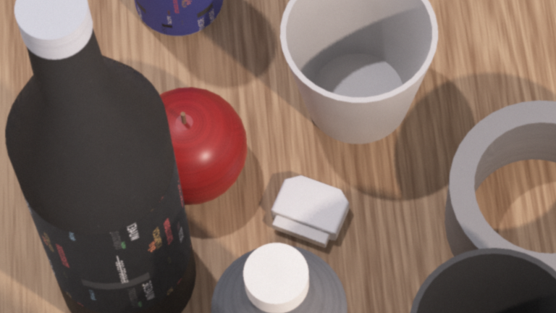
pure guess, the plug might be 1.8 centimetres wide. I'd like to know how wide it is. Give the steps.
Distance from the camera ~ 100.2 cm
Endpoints: (277, 198), (343, 222)
Span in pixels = sqrt((343 - 277)**2 + (222 - 198)**2) = 70 px
Focal length ~ 1810 px
Physical span = distance from the camera * span in pixels / focal length = 100.2 * 70 / 1810 = 3.9 cm
